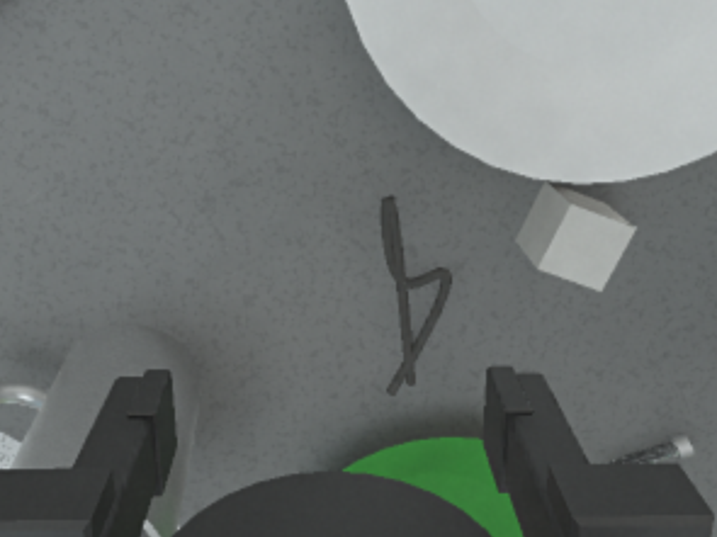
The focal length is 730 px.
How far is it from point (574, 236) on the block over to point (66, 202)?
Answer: About 9 in.
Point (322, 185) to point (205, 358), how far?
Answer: About 4 in.
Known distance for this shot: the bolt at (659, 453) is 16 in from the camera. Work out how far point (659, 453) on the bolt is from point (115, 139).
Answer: About 13 in.
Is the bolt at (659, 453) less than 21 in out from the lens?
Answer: Yes.
